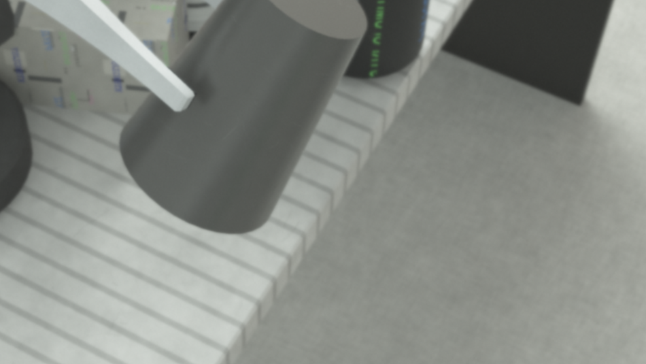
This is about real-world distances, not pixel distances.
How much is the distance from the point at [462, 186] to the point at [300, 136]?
That's roughly 135.7 cm.
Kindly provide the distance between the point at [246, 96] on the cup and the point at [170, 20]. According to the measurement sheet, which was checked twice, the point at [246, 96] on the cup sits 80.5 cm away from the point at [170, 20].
It comes to 80.5 cm.
